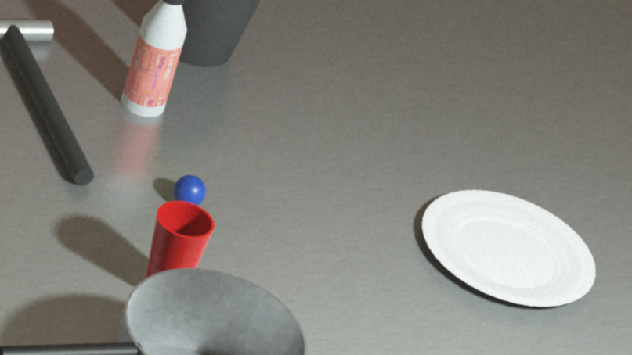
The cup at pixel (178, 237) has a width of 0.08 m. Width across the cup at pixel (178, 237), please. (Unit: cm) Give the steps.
Real size = 8.0 cm (your figure)
Answer: 8.0 cm
